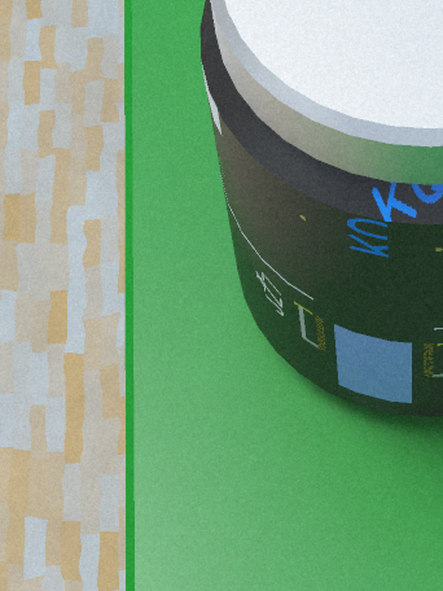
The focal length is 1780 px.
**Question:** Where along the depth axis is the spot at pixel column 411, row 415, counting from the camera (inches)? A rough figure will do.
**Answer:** Somewhere near 14 in.

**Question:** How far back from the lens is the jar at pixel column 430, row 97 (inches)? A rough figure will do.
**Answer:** Estimated at 11 in.

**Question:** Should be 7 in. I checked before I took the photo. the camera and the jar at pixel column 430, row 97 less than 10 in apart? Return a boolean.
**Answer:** True

